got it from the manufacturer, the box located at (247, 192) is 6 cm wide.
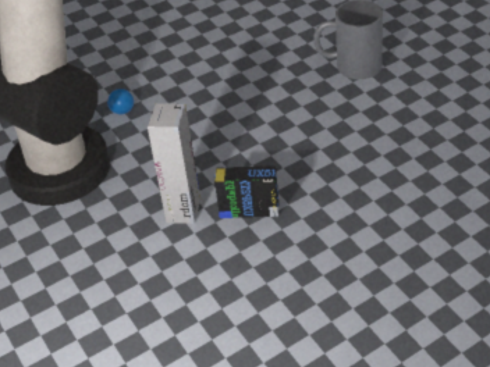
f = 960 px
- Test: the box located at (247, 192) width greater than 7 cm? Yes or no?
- no
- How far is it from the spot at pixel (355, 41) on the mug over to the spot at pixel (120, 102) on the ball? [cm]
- 27 cm
